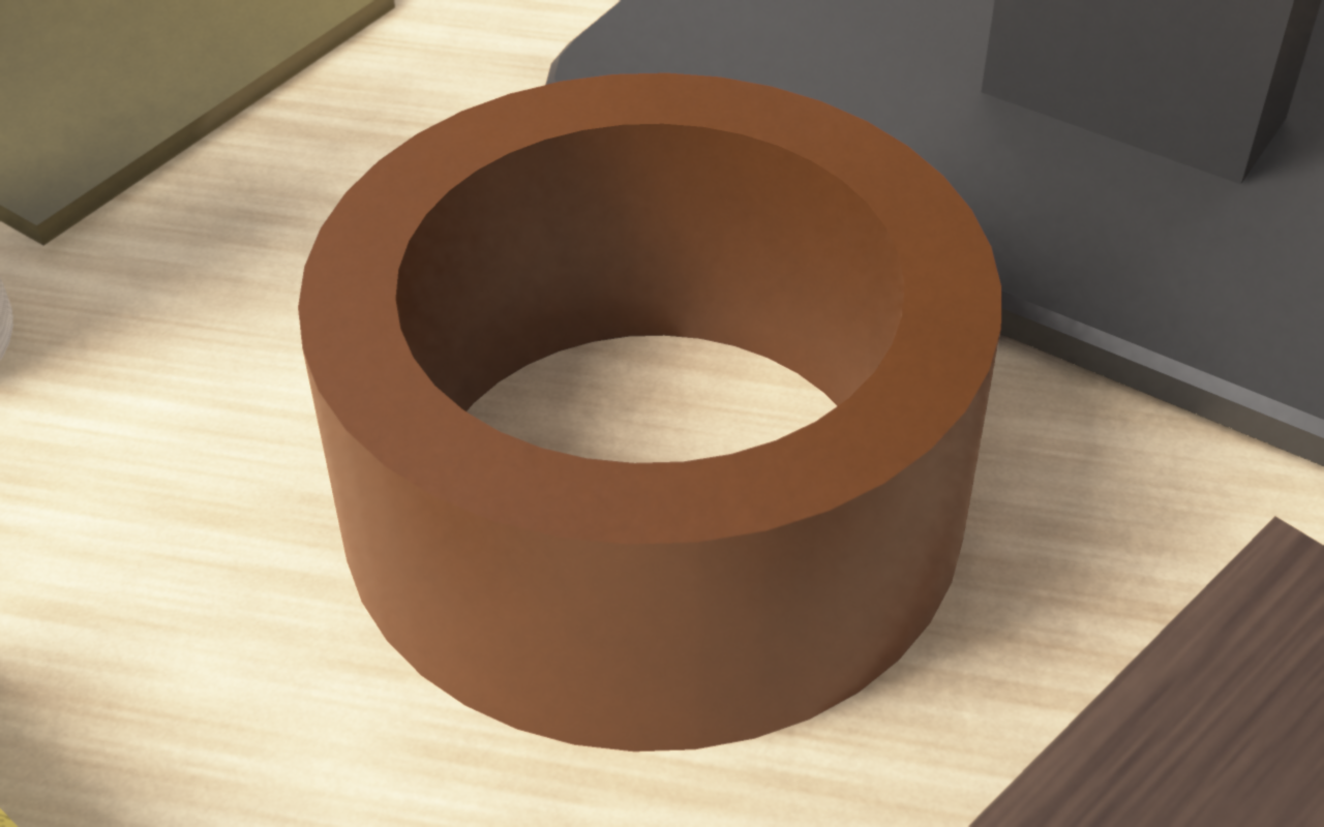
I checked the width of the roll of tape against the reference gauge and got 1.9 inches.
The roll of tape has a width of 1.9 inches.
